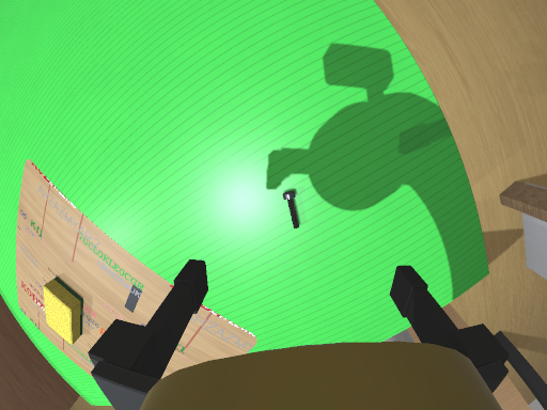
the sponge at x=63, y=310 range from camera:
27 centimeters.
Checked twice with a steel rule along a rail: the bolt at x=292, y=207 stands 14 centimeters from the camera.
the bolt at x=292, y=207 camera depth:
14 centimeters.
